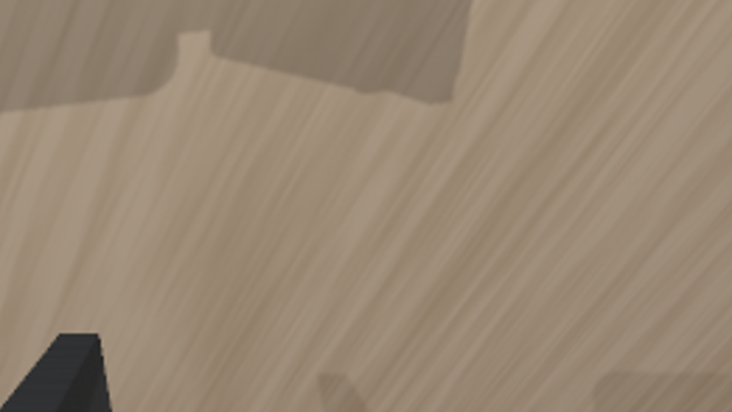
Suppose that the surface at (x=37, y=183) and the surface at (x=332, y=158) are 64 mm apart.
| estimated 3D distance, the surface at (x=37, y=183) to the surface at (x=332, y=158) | 64 mm |
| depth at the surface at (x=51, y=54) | 162 mm |
